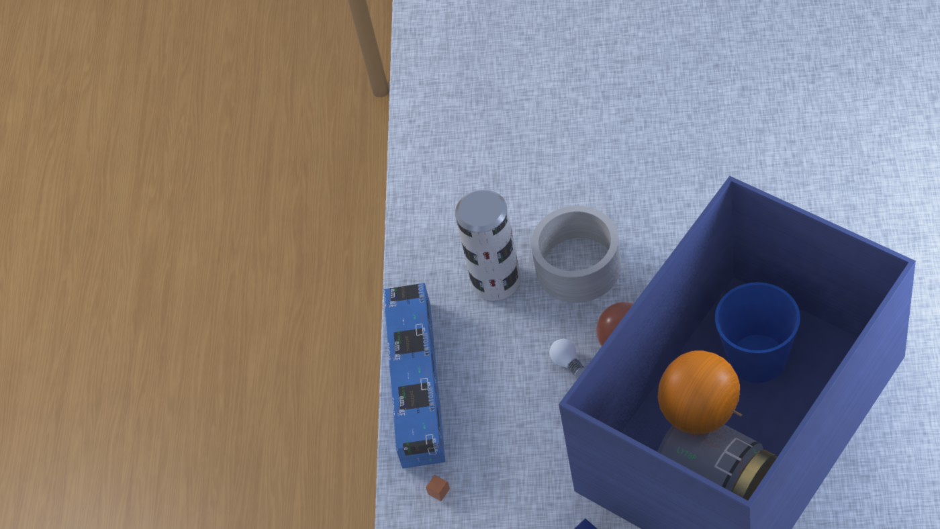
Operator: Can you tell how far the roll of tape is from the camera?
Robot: Around 6.5 ft
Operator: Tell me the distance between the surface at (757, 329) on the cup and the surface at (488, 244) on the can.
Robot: Around 0.9 ft
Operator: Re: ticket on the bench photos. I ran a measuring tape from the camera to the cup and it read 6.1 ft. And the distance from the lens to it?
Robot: 6.1 ft
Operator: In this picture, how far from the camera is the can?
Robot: Around 6.1 ft
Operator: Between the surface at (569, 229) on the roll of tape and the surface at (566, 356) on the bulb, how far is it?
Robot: Around 0.5 ft
